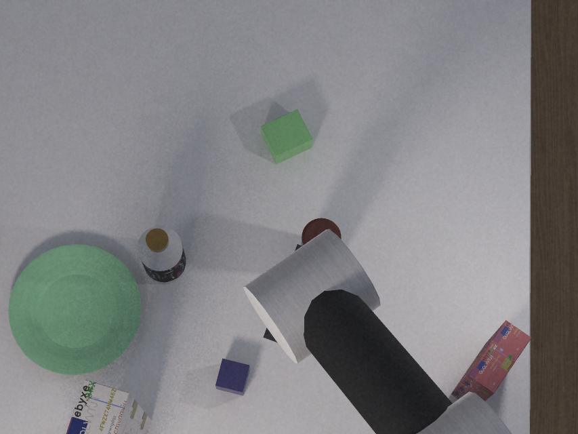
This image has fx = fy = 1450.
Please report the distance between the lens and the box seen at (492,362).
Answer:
About 6 ft from the camera.
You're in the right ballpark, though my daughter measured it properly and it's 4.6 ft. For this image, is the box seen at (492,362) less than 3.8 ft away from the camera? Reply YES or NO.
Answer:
NO
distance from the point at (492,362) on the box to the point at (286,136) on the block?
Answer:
Straight line: 1.1 ft.
